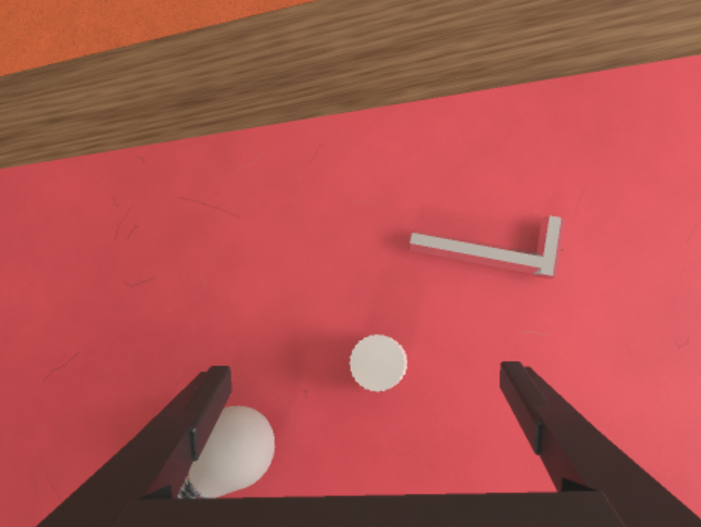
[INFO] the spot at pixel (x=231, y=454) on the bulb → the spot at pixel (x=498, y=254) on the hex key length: 12.5 cm
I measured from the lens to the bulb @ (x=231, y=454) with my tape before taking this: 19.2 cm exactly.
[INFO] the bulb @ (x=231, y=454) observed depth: 19.2 cm
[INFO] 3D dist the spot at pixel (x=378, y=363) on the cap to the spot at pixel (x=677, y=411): 11.4 cm
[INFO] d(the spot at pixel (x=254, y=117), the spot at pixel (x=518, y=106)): 12.3 cm
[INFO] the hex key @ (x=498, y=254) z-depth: 20.9 cm
